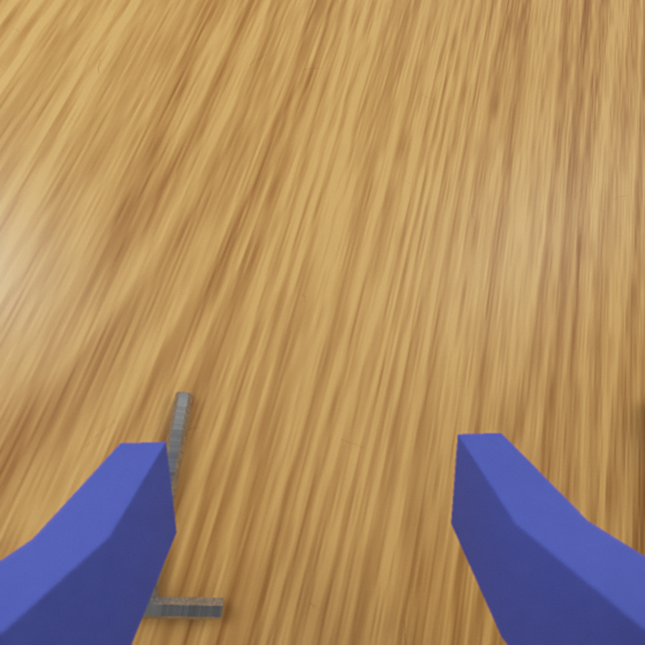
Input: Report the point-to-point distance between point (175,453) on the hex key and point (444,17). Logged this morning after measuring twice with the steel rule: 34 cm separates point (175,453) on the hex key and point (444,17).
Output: 34 cm
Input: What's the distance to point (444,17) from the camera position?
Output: Around 31.8 cm
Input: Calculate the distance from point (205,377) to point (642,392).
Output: Around 25.5 cm
